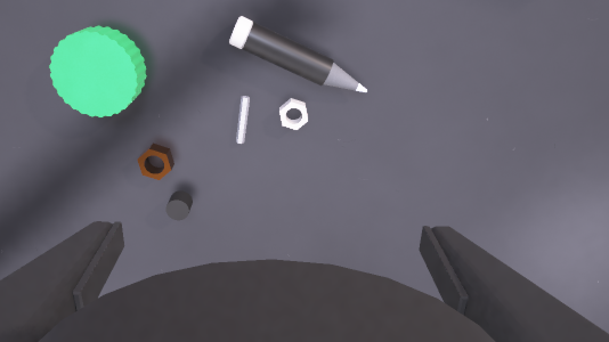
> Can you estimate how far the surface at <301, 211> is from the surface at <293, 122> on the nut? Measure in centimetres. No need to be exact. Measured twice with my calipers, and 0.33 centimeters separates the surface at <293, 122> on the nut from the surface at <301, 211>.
That 0.33 centimeters doesn't fit this picture. I'd estimate 7 centimeters.
